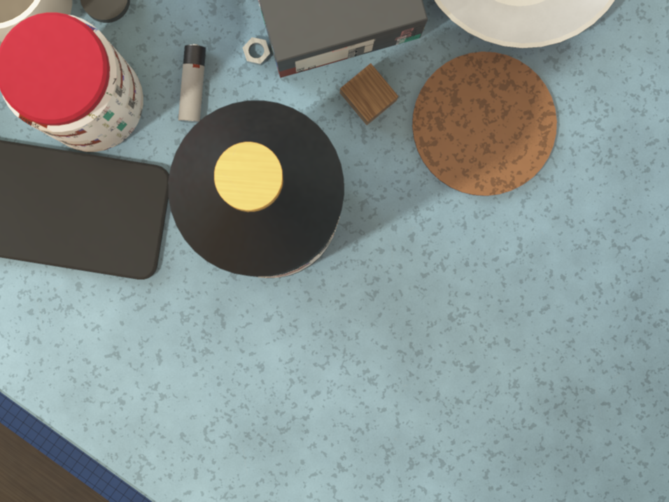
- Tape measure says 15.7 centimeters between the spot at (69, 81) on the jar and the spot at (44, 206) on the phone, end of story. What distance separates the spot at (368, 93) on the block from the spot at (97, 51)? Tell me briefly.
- Straight line: 20 centimeters.
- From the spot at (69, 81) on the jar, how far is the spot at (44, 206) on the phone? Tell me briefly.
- I get 15.7 centimeters.
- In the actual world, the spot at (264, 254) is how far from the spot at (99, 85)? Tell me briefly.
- It comes to 17.2 centimeters.
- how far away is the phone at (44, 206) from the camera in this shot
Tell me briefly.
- The camera is 91.2 centimeters from the phone at (44, 206).
